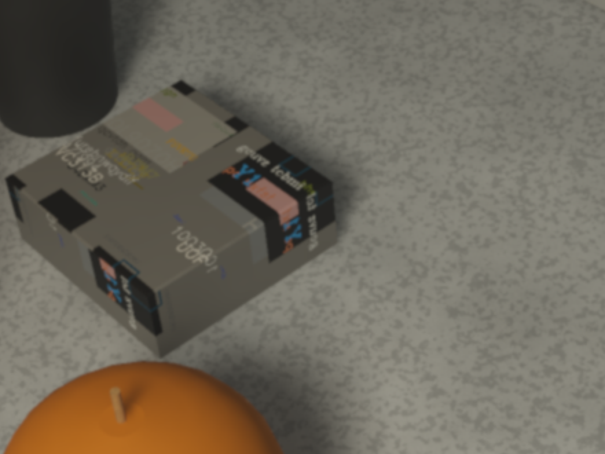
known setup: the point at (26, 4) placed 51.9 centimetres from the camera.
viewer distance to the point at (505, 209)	51.6 centimetres
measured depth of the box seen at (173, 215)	48.2 centimetres
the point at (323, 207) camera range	49.3 centimetres
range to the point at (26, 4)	51.9 centimetres
